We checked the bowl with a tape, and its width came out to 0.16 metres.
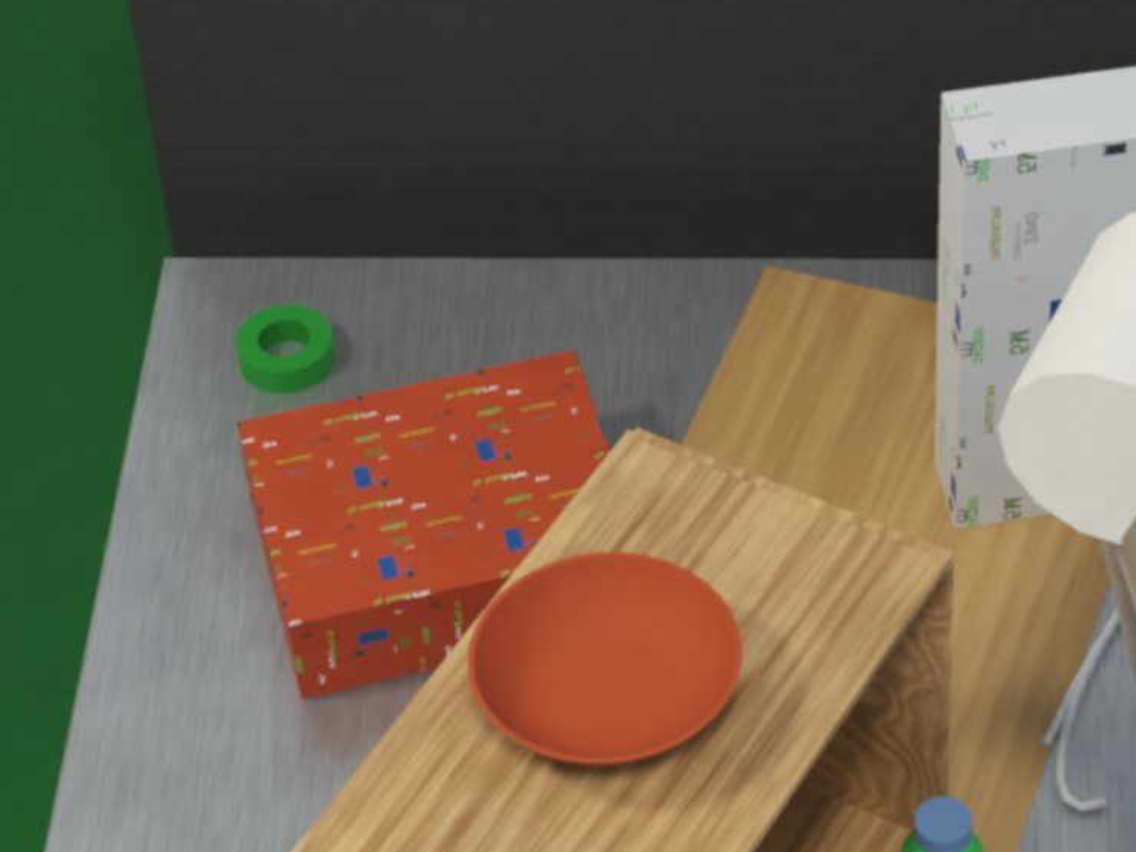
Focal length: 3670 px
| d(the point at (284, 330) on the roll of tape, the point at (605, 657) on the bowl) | 0.7 metres. |
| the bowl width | 0.16 metres. |
